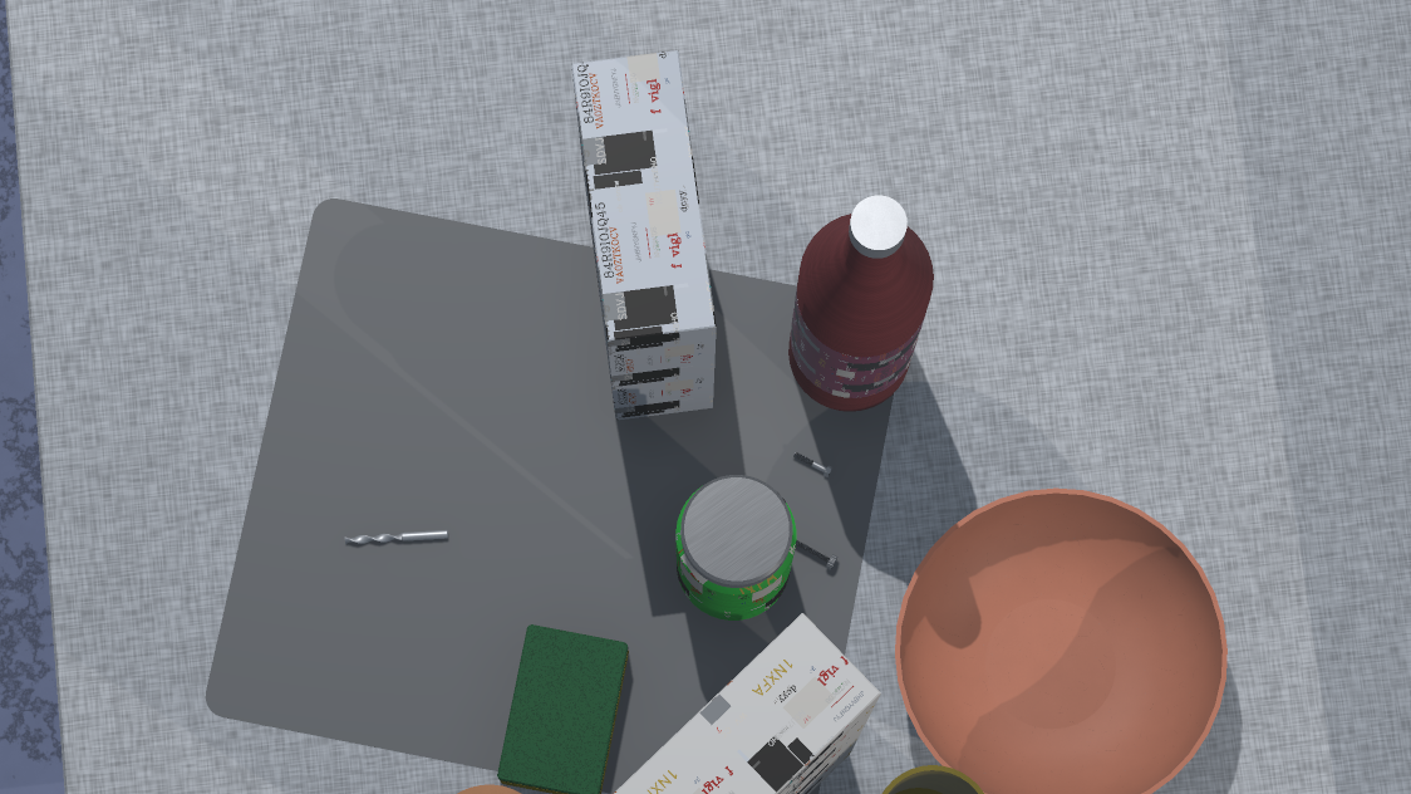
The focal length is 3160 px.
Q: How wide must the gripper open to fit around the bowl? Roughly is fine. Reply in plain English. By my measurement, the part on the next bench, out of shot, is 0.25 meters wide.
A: The width across the bowl works out to 0.2 meters.
